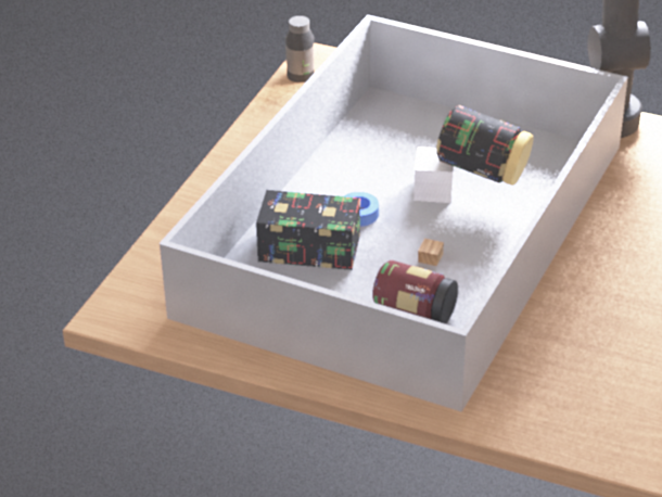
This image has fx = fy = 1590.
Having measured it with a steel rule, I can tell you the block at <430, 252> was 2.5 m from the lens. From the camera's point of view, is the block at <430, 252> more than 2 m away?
Yes
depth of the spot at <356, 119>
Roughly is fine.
Depth: 2.8 m.
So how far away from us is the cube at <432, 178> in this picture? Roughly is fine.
2.6 m.
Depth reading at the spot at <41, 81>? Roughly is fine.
The depth is 4.6 m.
